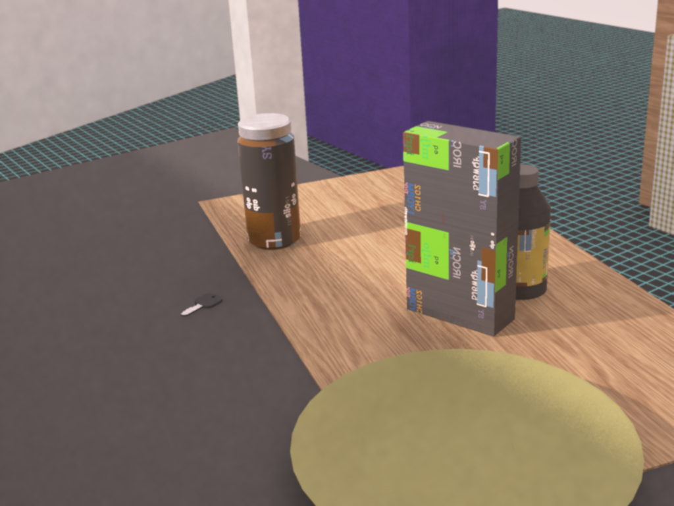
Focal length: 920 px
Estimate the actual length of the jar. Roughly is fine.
I make the jar about 6 in.
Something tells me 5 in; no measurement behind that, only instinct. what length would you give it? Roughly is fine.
I'd say 6 in.
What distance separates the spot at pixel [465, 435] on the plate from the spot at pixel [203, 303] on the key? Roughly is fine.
Somewhere around 13 in.
